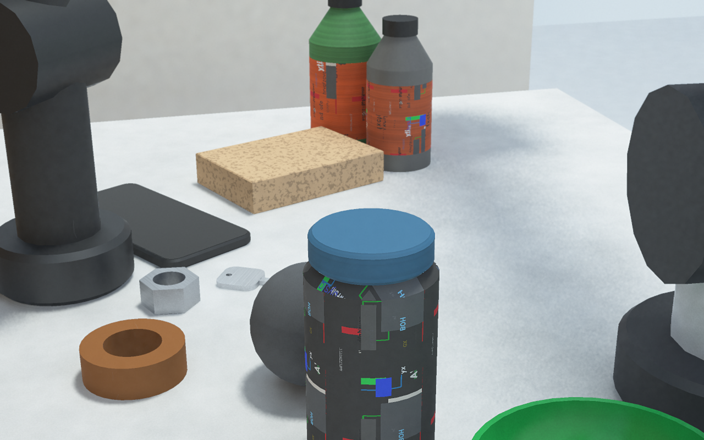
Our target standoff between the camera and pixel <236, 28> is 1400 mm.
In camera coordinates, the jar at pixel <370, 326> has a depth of 449 mm.
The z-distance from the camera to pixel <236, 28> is 1132 mm.
